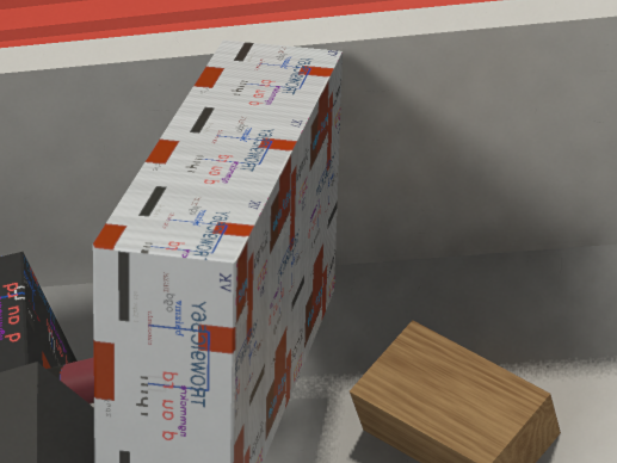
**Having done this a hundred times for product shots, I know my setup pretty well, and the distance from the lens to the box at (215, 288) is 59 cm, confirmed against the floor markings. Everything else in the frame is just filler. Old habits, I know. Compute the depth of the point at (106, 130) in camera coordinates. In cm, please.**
75.2 cm.

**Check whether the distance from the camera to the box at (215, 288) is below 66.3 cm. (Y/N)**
Y.

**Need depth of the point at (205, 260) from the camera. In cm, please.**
58.7 cm.

